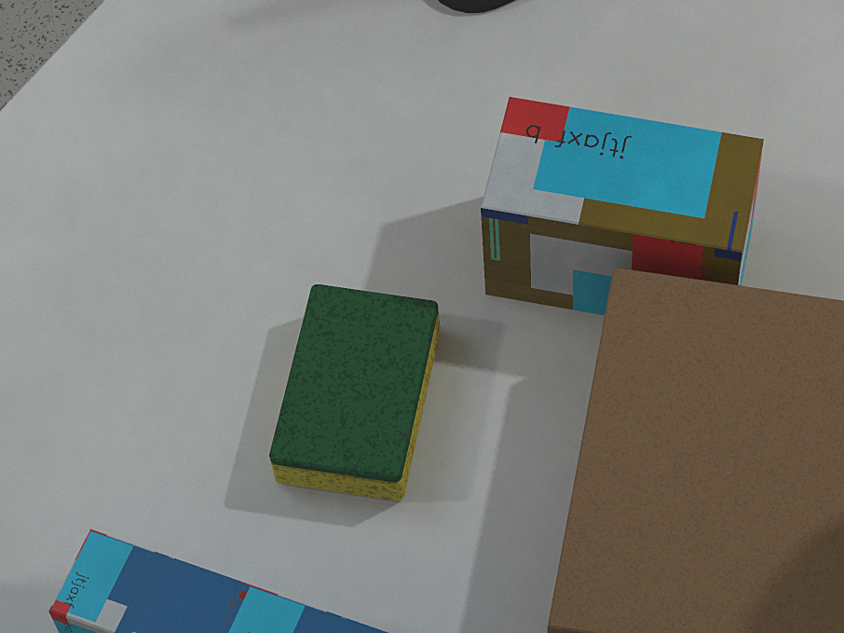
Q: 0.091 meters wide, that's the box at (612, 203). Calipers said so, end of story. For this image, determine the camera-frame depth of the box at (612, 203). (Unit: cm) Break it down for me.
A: Real span = 9.1 cm (given)
Opposite edges: (485, 193), (750, 238)
Apparent span = sqrt((750 - 485)**2 + (238 - 193)**2) = 269 px
Focal length ~ 2410 px
Distance = focal length * real span / apparent span = 2410 * 9.1 / 269 = 81.5 cm
